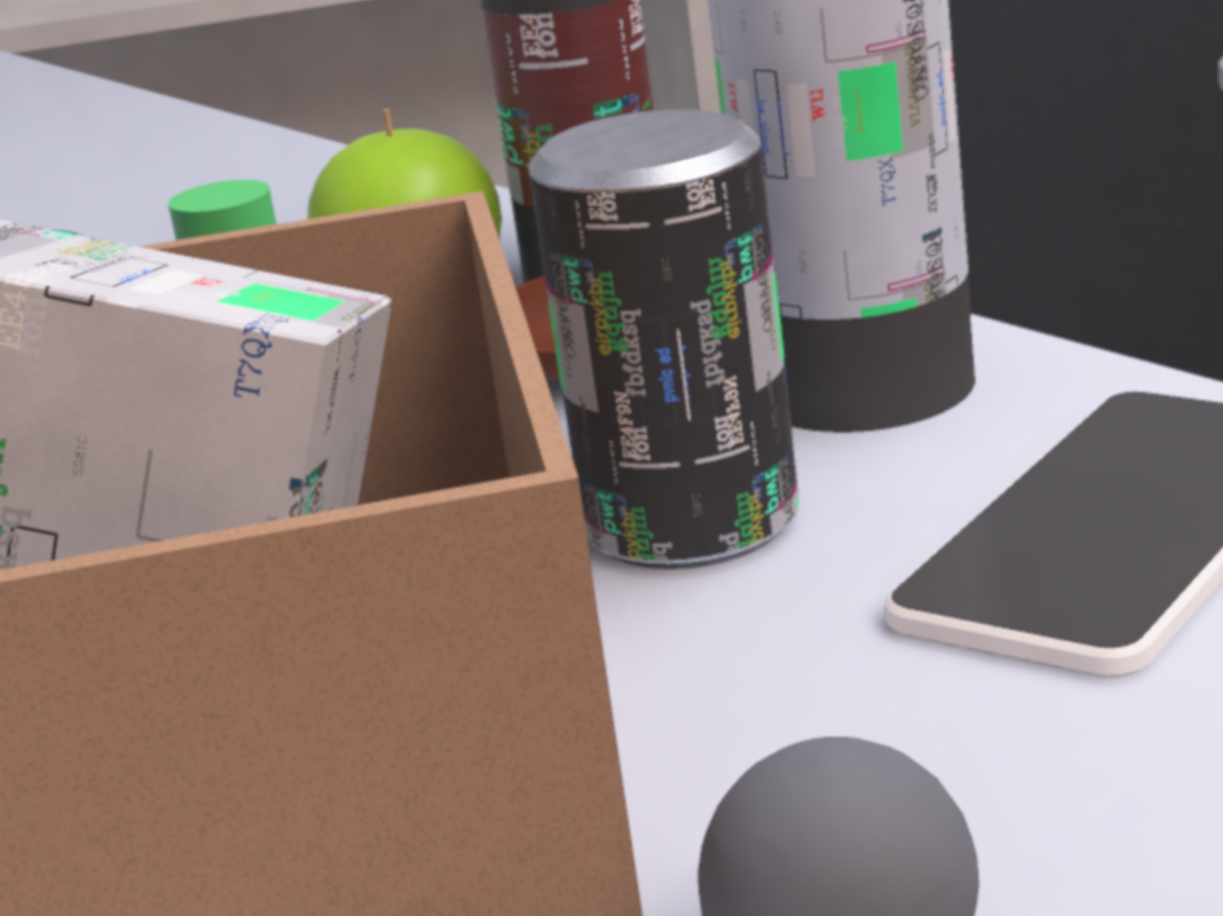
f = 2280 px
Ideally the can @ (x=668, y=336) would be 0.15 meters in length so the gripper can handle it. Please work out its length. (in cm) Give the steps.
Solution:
Distance from the camera ≈ 66.0 cm
Endpoints: (639, 112), (690, 566)
Apparent size = √((690 − 639)² + (566 − 112)²) = 457 px
Real size = distance from the camera × apparent size ÷ focal length = 66.0 × 457 ÷ 2280 = 13.2 cm
